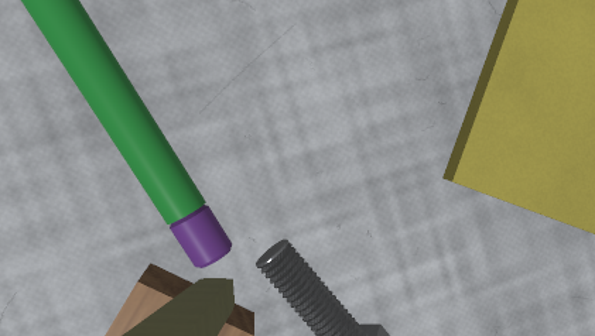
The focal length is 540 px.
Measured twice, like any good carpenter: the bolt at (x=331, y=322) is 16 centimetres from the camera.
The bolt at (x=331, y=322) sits 16 centimetres from the camera.
